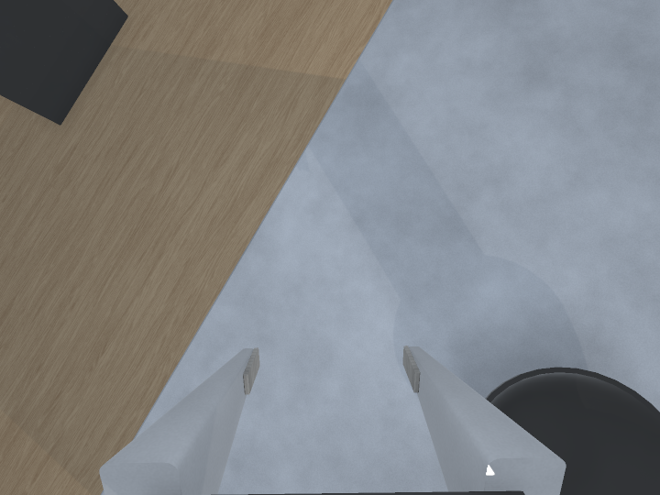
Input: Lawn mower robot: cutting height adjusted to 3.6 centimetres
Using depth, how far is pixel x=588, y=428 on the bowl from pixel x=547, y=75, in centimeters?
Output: 24.9 centimetres.
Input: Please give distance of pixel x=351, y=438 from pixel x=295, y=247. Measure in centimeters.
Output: 14.7 centimetres.
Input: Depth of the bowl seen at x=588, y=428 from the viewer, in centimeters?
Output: 18.8 centimetres.
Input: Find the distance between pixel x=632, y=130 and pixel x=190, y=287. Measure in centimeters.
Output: 102.7 centimetres.
